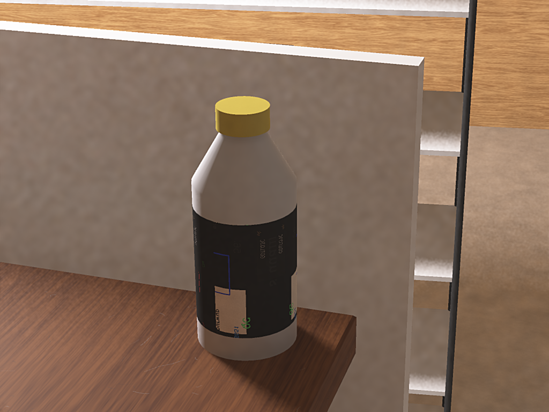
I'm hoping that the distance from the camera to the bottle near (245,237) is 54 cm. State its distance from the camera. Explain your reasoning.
Actual span ≈ 15.1 cm
Edges: (244, 96), (244, 360)
Span in the image = 360 - 96 = 264 px
Focal length ≈ 1170 px
Depth = focal length * actual span / span in the image = 1170 * 15.1 / 264 = 66.9 cm
